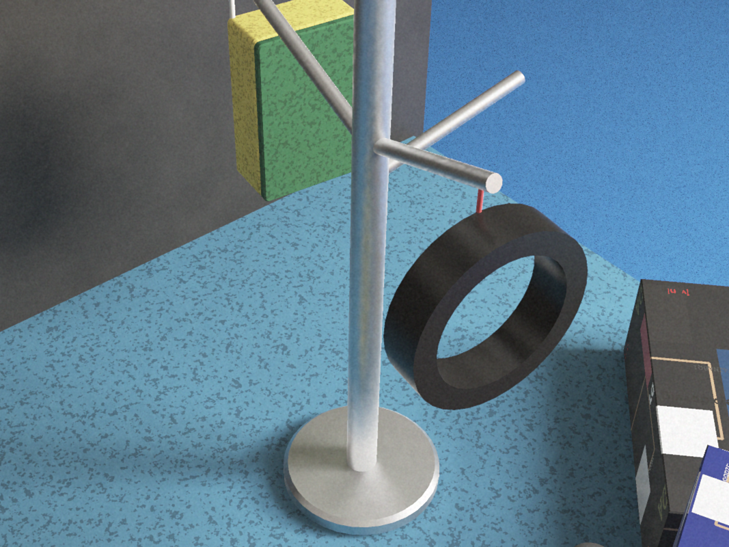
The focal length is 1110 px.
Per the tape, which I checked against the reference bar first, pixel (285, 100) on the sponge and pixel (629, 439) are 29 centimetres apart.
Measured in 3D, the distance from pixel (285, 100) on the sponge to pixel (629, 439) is 29 centimetres.
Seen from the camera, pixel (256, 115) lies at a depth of 58.6 centimetres.
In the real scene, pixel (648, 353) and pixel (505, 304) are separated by 13.7 centimetres, point to point.
